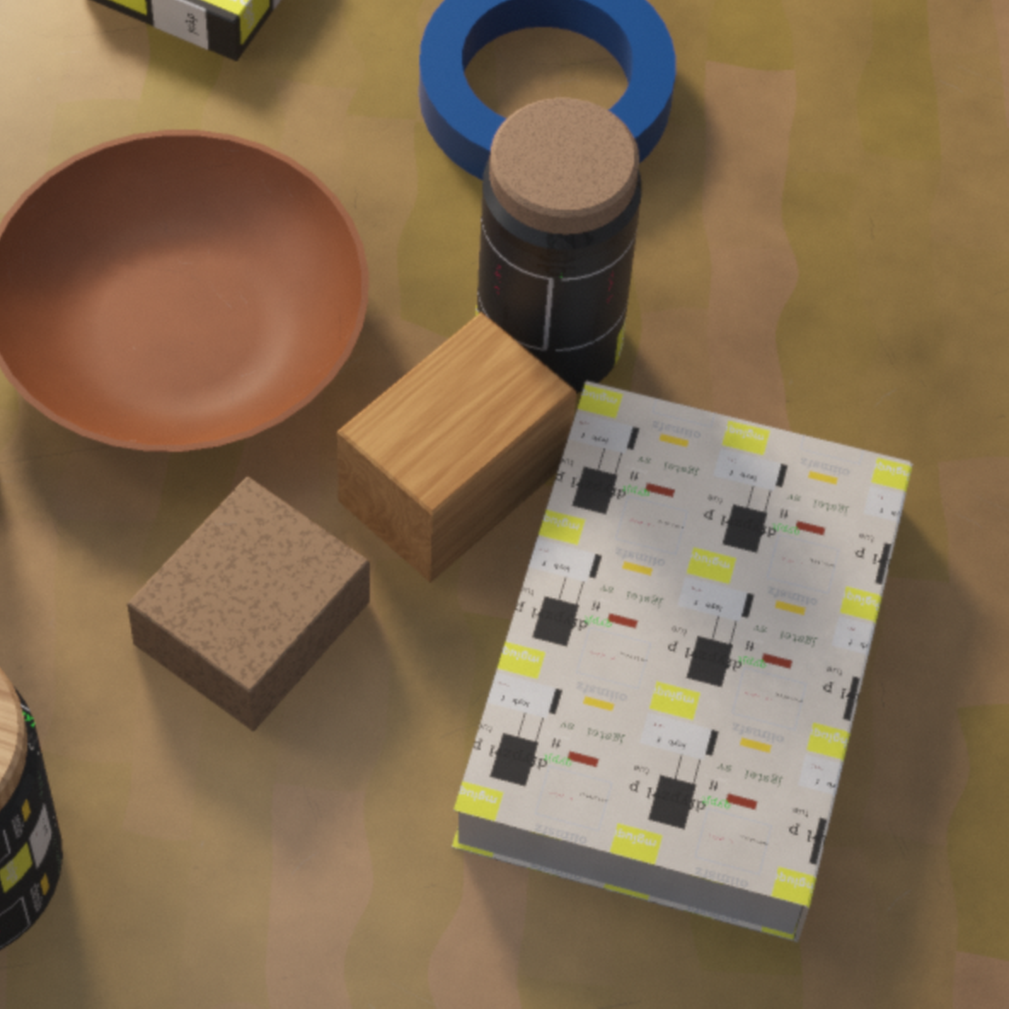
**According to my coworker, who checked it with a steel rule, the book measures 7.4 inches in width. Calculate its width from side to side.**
7.4 inches

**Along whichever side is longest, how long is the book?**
11 inches

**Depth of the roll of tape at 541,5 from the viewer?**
72.4 inches

